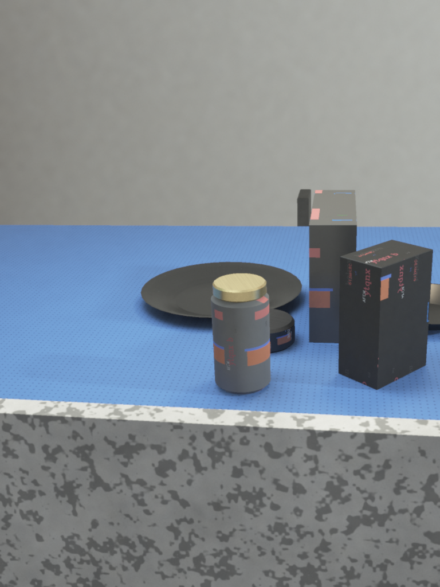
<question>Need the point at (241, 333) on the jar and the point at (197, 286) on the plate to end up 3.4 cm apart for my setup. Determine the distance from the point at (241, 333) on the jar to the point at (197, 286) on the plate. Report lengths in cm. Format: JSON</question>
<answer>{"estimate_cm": 39.6}</answer>
